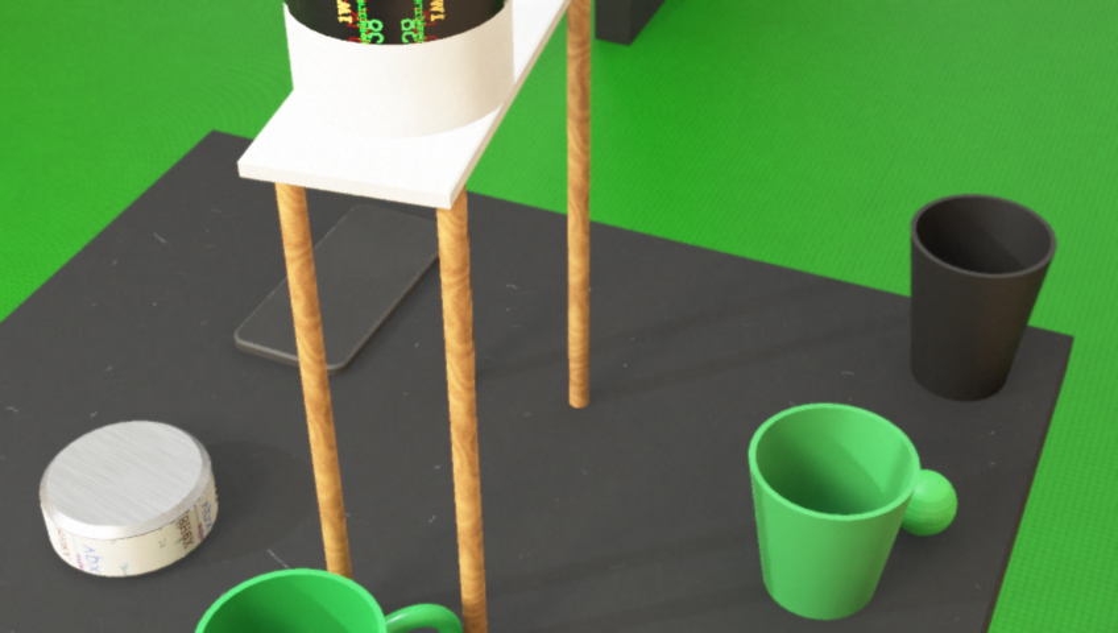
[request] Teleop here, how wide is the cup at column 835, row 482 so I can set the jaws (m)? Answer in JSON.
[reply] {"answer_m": 0.072}
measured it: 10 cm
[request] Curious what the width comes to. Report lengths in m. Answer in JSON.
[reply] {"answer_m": 0.1}
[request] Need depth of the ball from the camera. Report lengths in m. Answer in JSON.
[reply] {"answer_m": 1.162}
